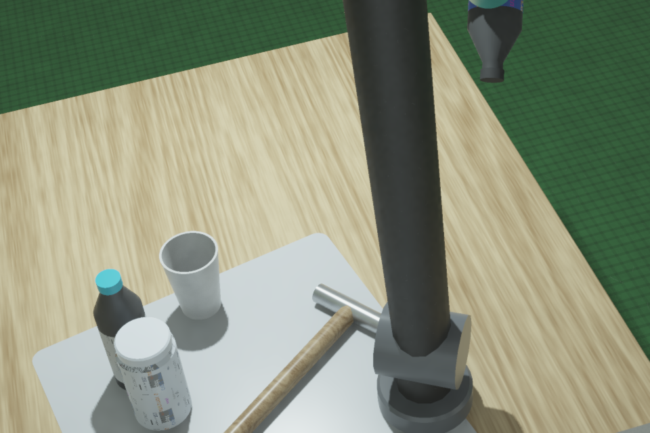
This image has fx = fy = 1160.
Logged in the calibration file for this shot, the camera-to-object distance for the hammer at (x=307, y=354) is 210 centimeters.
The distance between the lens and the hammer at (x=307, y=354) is 210 centimeters.
